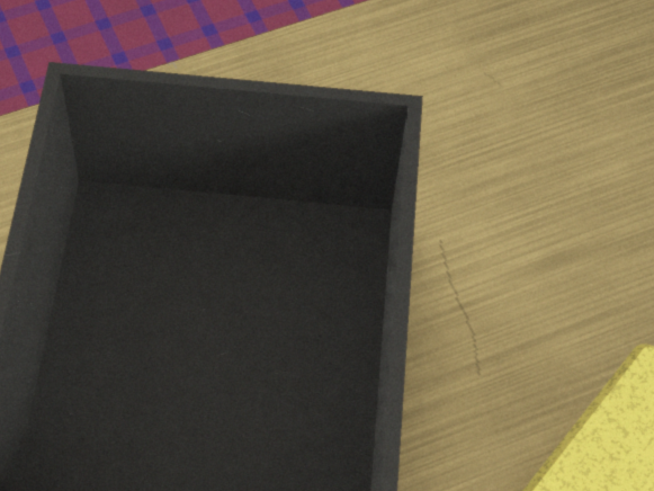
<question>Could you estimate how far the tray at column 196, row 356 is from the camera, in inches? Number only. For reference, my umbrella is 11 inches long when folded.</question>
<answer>13.9</answer>
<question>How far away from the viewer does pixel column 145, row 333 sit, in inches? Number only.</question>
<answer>14</answer>
